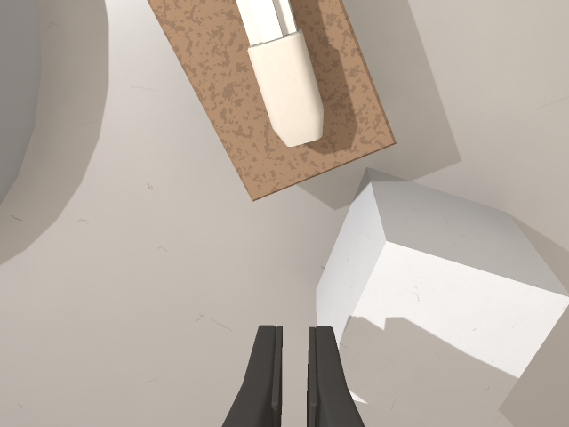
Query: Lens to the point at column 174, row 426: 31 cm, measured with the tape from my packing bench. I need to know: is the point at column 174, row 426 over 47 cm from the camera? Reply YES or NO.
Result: NO.
